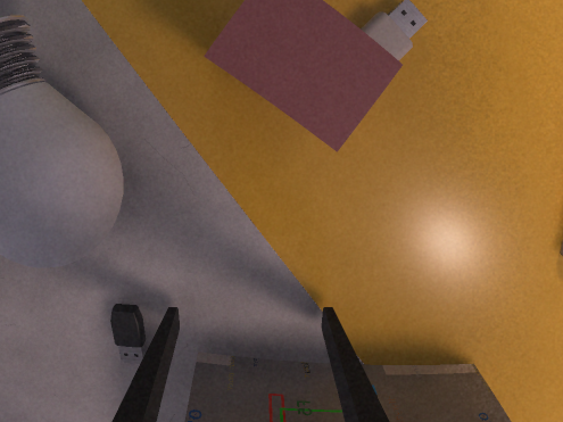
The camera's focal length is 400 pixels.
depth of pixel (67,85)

~14 cm.

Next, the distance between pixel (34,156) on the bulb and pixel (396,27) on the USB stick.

~12.8 cm.

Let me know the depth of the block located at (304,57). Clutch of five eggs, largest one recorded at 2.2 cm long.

~10.2 cm.

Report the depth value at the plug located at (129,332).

~16.9 cm.

